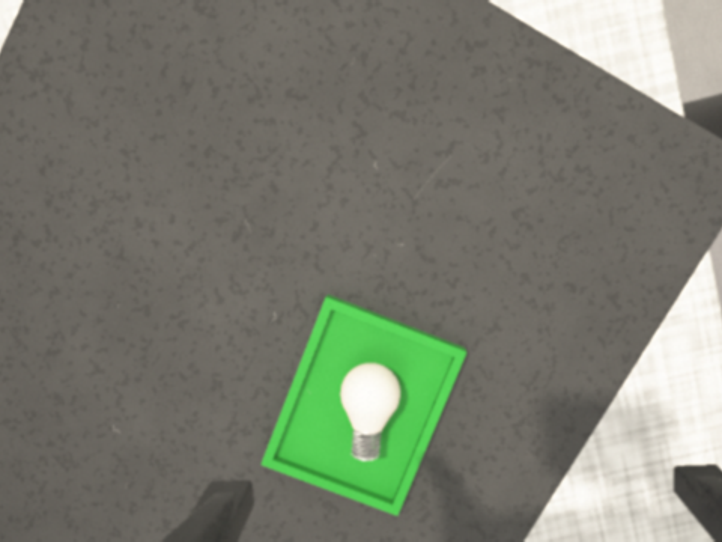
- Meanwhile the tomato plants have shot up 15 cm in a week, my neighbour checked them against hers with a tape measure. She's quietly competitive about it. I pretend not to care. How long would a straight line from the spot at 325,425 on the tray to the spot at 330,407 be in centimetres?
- I'd say 1.2 cm.
